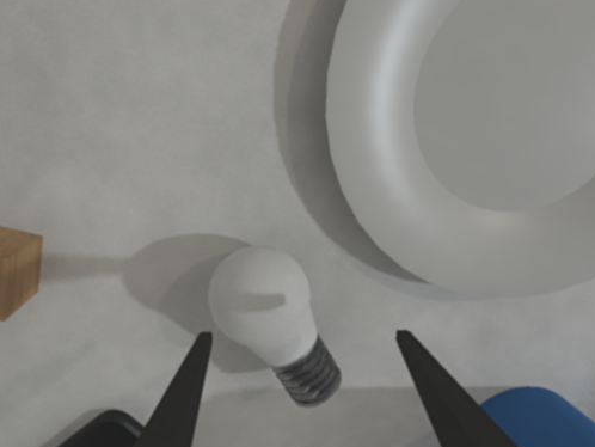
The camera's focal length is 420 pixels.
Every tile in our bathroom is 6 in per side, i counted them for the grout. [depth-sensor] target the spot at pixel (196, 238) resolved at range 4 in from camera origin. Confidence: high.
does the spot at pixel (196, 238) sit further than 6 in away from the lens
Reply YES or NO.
NO

